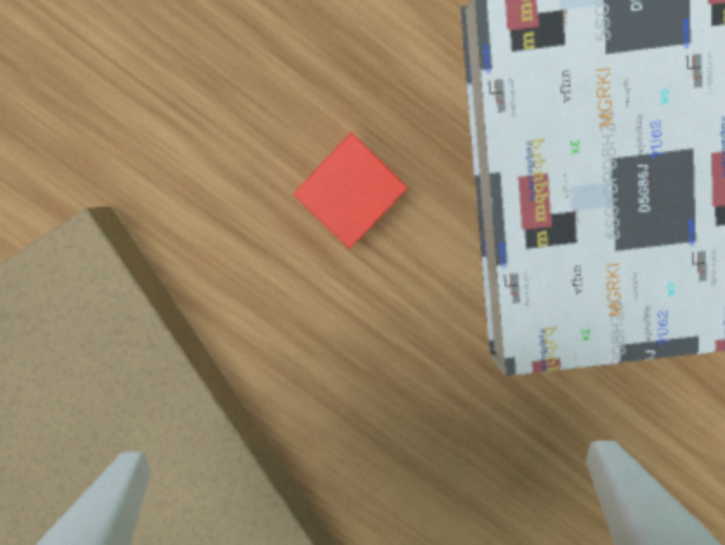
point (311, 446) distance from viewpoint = 10.9 in
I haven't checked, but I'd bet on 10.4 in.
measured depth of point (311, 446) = 10.9 in
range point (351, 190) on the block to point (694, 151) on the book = 4.9 in
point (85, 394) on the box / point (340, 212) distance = 4.9 in
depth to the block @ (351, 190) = 9.5 in
